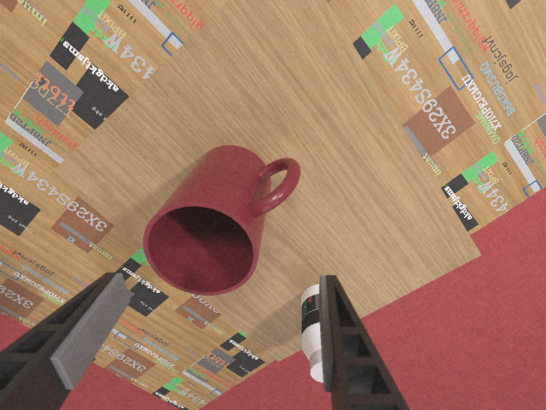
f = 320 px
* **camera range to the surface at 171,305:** 383 millimeters
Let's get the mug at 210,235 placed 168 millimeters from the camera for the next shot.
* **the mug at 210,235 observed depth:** 279 millimeters
